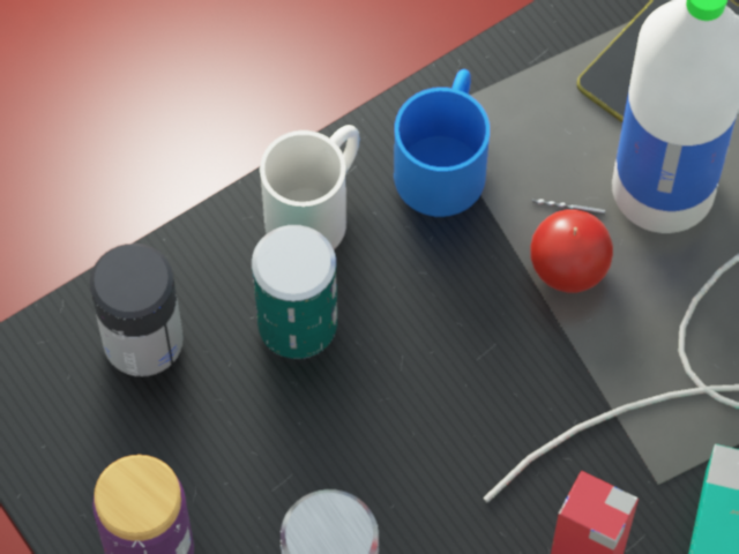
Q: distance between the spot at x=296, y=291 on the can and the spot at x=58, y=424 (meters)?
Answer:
A straight line from the spot at x=296, y=291 on the can to the spot at x=58, y=424 would be 0.24 meters long.
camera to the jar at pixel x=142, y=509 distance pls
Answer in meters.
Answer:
The jar at pixel x=142, y=509 has a depth from the camera of 1.89 meters.
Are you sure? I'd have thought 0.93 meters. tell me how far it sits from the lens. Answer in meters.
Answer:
The z-distance from the camera to the jar at pixel x=142, y=509 is 1.89 meters.
